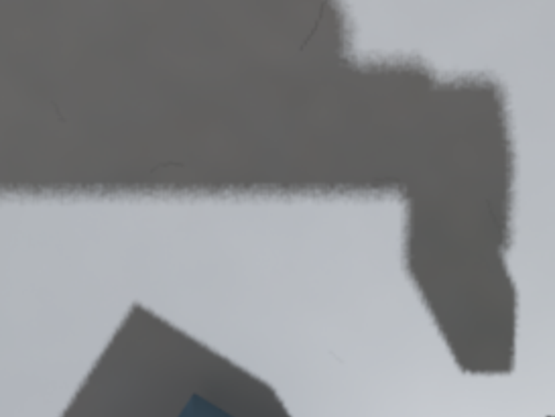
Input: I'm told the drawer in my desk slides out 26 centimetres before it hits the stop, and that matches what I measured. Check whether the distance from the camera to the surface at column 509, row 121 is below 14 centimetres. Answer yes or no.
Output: no
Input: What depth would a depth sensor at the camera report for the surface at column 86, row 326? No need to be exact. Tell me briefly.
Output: Close to 18 centimetres.
